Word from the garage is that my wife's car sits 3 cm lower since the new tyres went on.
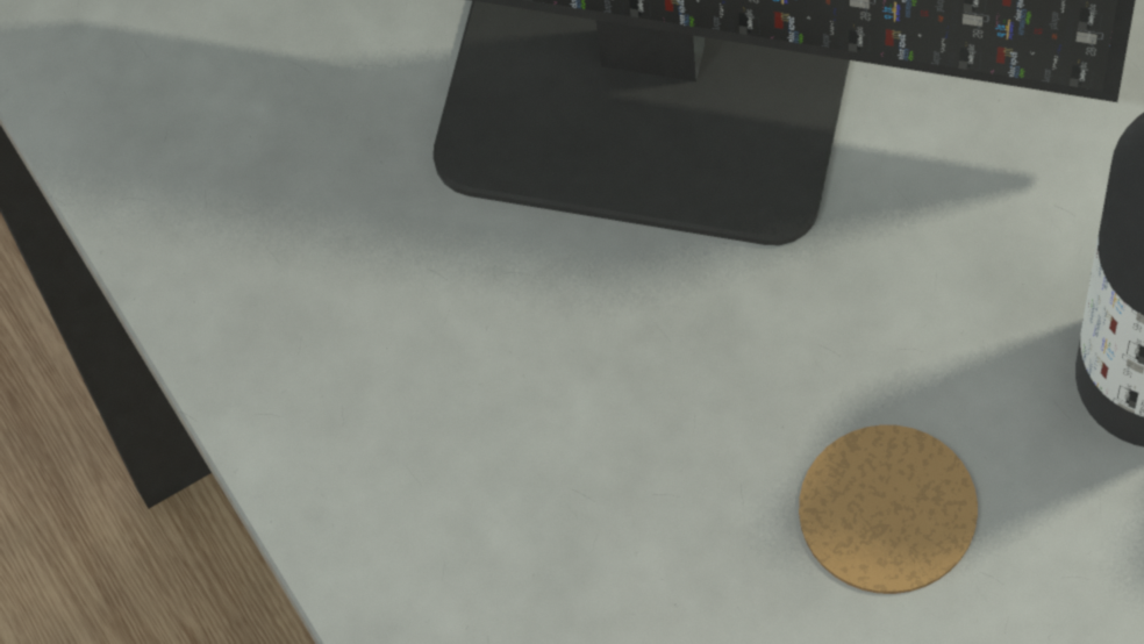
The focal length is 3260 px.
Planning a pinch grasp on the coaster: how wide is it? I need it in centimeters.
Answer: 9 cm
